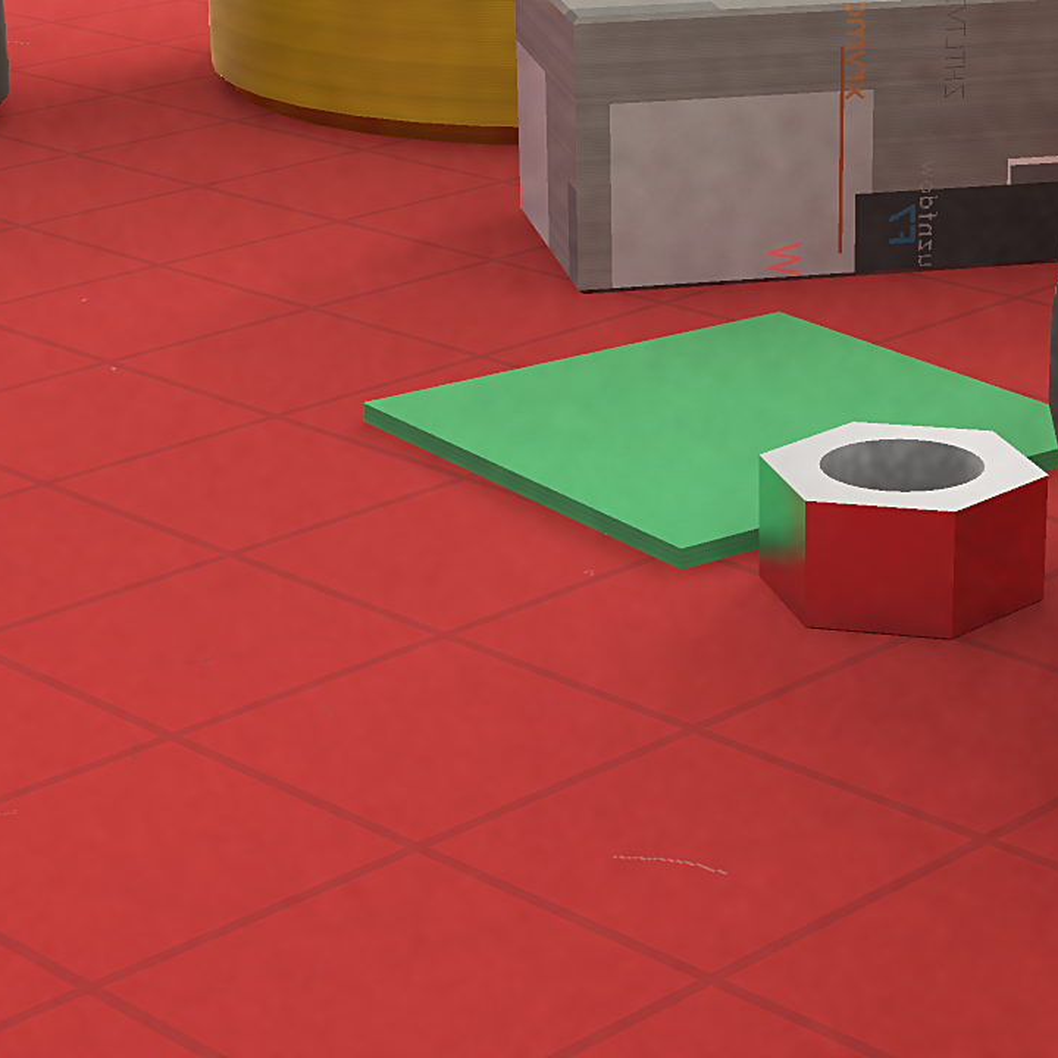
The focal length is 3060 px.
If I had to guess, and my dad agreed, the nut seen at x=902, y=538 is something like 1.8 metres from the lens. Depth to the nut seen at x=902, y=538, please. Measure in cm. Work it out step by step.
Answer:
Physical span ≈ 2.9 cm
Endpoints: (760, 521), (1045, 540)
Span in the image = √((1045 - 760)² + (540 - 521)²) = 286 px
Distance from the camera = focal length · physical span / span in the image = 3060 · 2.9 / 286 = 31.0 cm
